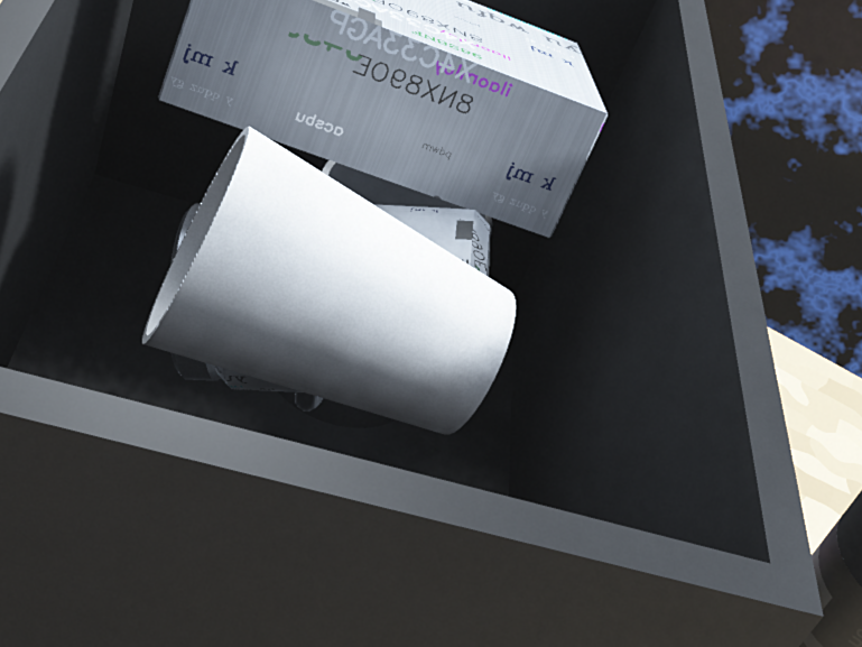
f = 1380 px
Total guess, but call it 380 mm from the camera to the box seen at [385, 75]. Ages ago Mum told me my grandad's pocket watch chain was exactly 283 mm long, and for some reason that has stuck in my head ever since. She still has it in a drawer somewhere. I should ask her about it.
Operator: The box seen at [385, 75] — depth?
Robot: I'd say 512 mm.
